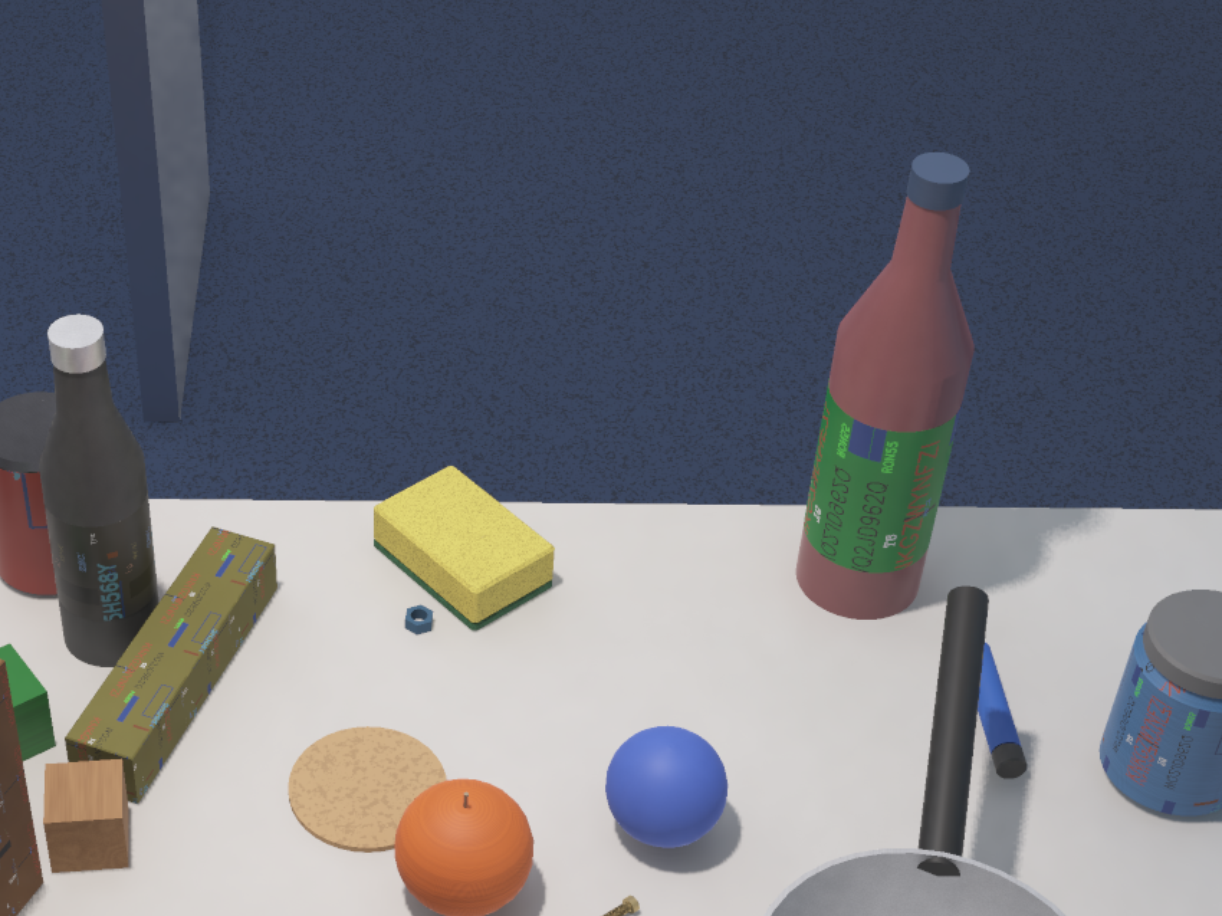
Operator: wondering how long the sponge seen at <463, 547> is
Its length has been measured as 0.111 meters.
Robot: It's 0.111 meters long.
